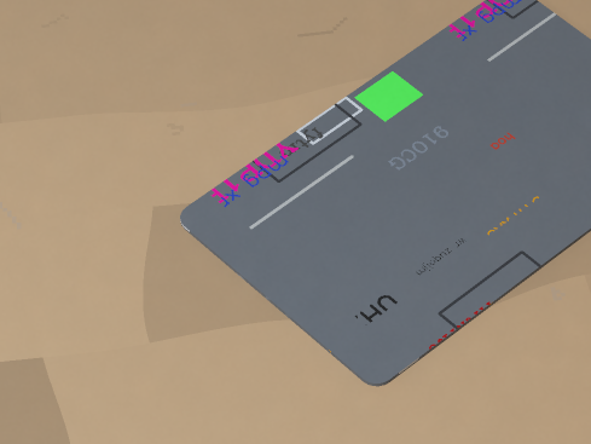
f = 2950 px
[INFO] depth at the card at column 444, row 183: 53.6 centimetres
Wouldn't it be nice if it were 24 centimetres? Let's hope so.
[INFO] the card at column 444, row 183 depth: 53.6 centimetres
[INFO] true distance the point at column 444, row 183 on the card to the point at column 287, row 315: 4.1 centimetres
